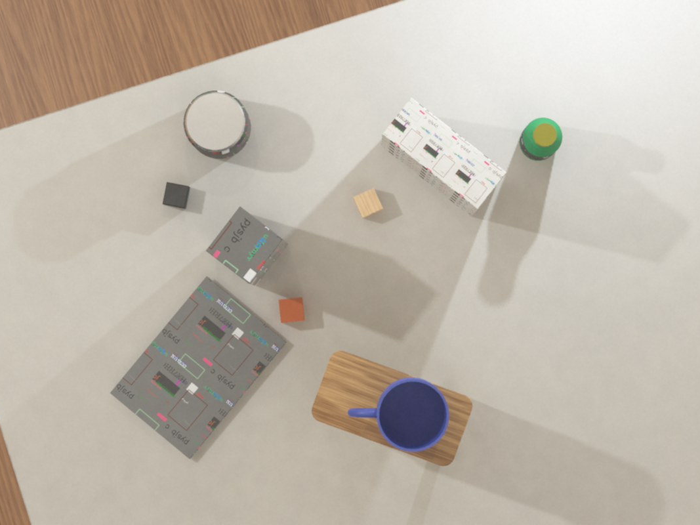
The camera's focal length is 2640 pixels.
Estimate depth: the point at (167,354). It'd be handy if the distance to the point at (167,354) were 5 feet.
11.6 feet
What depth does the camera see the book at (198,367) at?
11.6 feet
